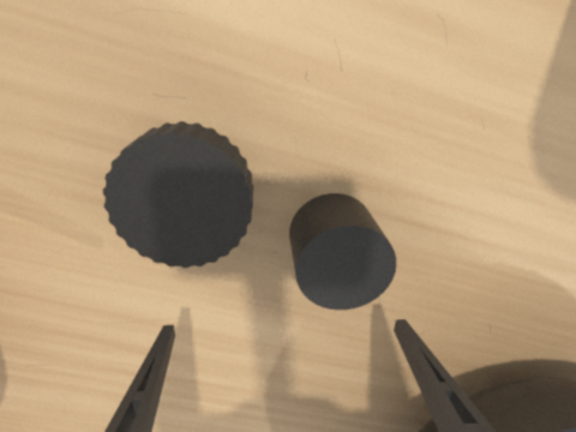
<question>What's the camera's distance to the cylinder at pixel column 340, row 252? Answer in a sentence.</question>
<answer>Its depth is about 0.109 m.</answer>
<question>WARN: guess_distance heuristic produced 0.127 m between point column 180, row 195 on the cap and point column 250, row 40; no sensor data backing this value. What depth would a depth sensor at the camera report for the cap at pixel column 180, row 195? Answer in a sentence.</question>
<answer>The depth is 0.106 m.</answer>
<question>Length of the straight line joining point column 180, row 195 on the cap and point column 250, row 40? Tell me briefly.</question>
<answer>Just about 0.051 m.</answer>
